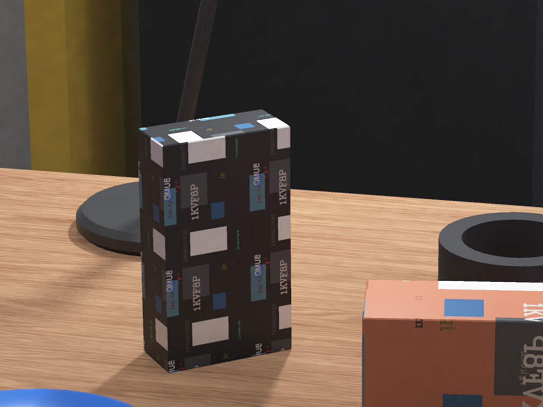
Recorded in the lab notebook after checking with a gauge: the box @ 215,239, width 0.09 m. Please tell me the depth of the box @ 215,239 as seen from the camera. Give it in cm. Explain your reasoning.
True size ≈ 9.0 cm (your figure)
Edges: (140, 243), (290, 239)
Size in the image = √((290 − 140)² + (243 − 239)²) = 150 px
Focal length ≈ 2480 px
Depth = focal length × true size ÷ size in the image = 2480 × 9.0 ÷ 150 = 148.8 cm
